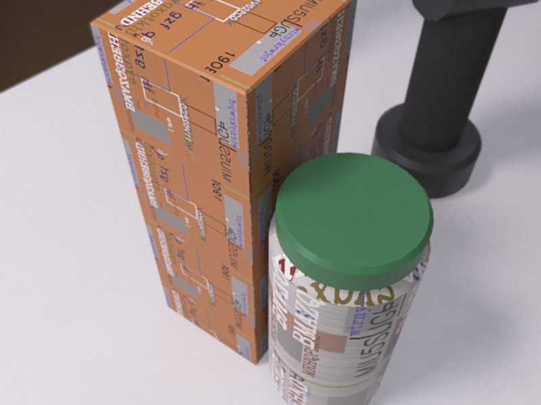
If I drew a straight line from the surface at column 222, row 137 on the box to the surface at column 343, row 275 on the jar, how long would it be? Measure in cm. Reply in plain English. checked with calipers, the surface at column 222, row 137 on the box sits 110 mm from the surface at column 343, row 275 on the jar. 11cm
